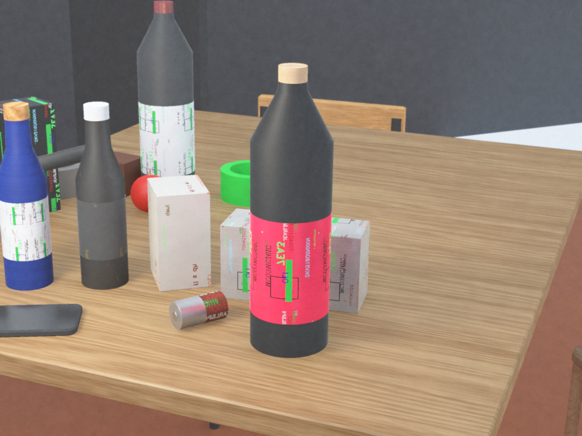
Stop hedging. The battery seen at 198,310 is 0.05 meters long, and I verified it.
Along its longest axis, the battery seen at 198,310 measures 0.05 meters.
